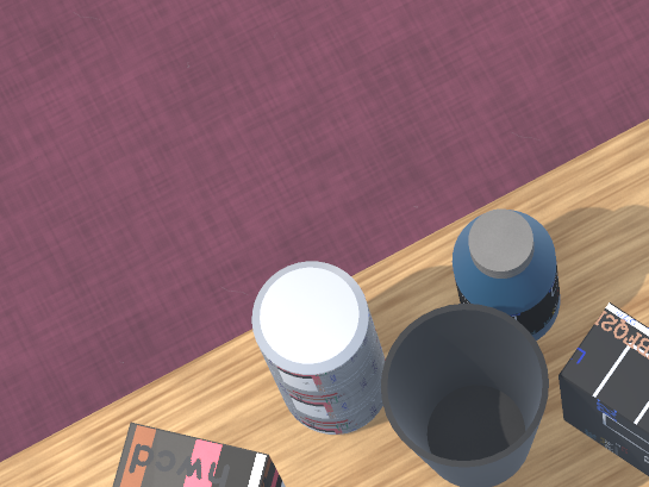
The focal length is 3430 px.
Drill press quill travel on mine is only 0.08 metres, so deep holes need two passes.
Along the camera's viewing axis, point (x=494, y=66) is 2.44 metres out.
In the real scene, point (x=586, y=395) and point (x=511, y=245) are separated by 0.08 metres, point to point.
